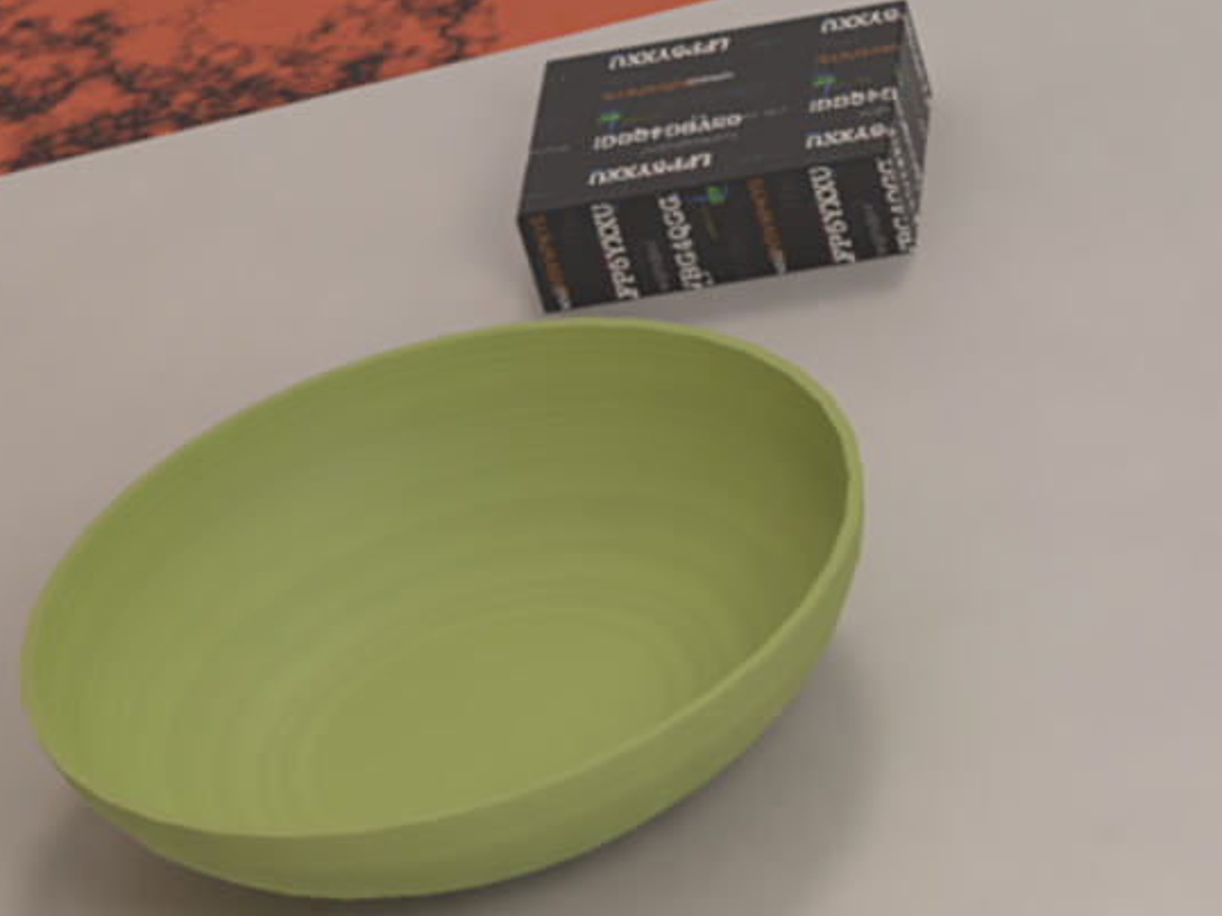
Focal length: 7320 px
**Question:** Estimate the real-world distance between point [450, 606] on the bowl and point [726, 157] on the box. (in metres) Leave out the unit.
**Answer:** 0.15

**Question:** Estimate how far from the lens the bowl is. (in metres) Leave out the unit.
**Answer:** 1.6

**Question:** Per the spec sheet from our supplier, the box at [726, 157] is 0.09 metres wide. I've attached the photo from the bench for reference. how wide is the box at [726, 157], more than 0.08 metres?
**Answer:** Yes

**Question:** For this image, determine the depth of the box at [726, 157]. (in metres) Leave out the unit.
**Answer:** 1.57

